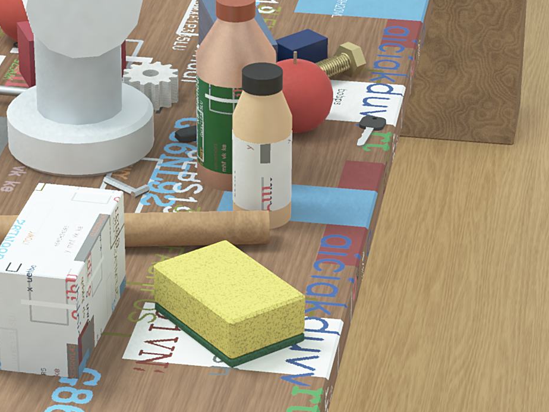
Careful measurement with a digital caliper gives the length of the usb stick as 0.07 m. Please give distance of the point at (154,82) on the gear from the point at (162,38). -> 0.14 m.
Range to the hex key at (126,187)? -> 1.79 m.
